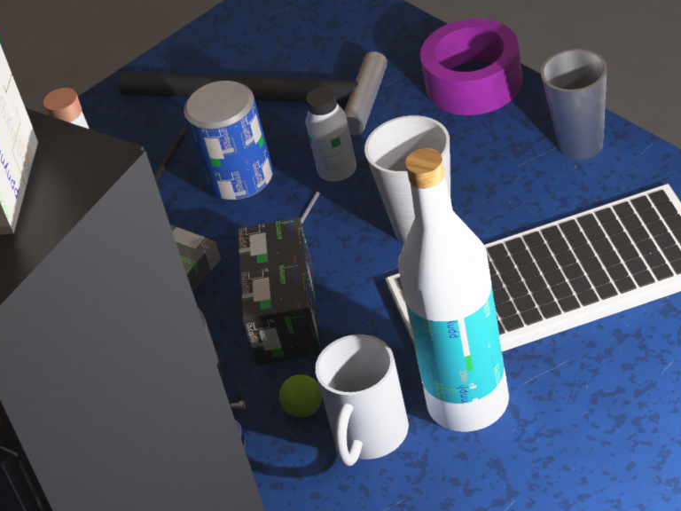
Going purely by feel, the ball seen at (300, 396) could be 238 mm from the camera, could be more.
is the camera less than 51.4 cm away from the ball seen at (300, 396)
no
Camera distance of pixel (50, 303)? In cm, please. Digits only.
116.8
